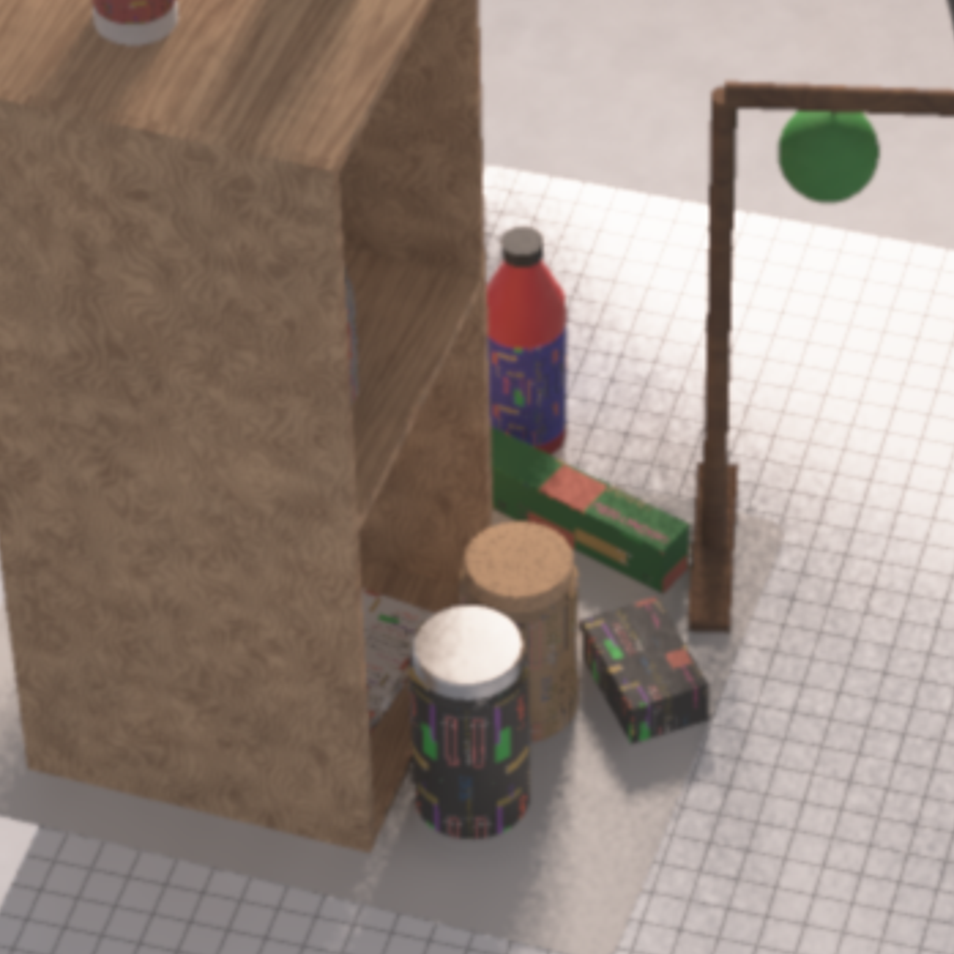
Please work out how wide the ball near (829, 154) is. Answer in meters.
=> About 0.07 meters.
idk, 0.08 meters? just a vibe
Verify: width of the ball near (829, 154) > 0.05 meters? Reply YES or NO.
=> YES.
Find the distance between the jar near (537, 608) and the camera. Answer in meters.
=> About 3.04 meters.
